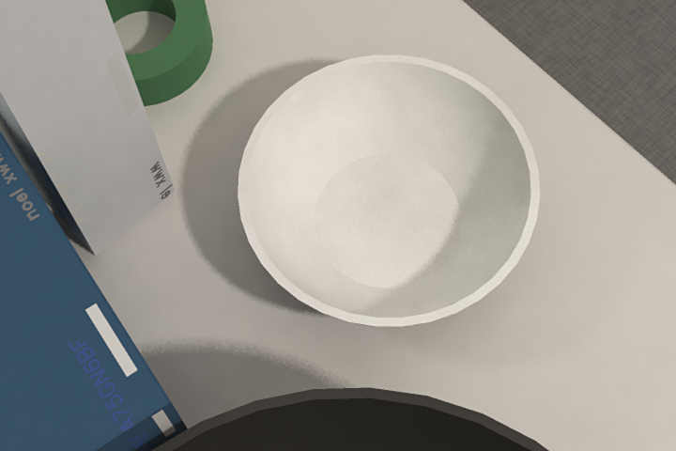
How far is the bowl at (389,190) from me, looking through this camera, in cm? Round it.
42 cm, roughly.
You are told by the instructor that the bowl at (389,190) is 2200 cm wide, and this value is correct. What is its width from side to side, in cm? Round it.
I think there's been a mix-up: it looks like 10 cm, not 2200 cm.
